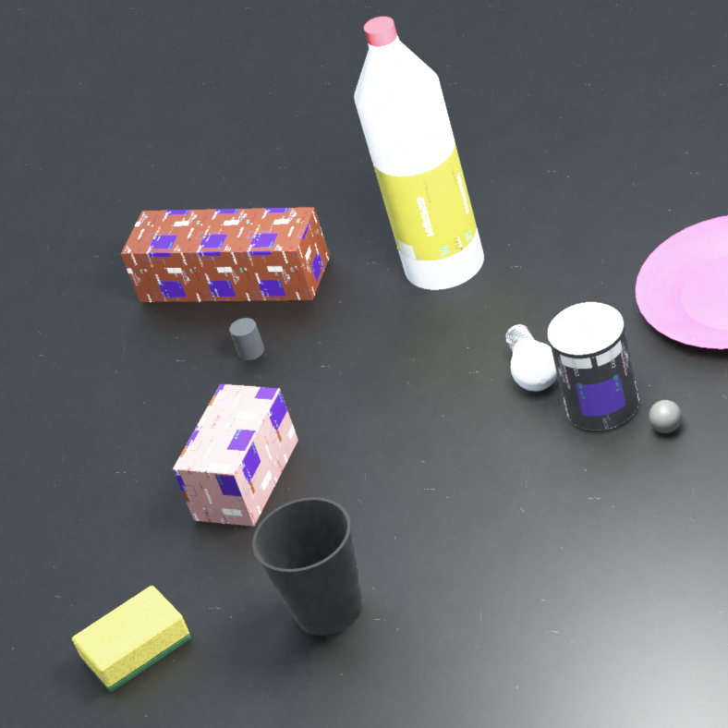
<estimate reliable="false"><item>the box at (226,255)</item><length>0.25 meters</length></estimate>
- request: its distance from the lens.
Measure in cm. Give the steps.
Physical size ≈ 22.1 cm
Opposite edges: (122, 257), (328, 253)
Size in pixels = √((328 - 122)² + (257 - 253)²) = 206 px
Focal length ≈ 2190 px
Depth = focal length · physical size / size in pixels = 2190 · 22.1 / 206 = 234.9 cm
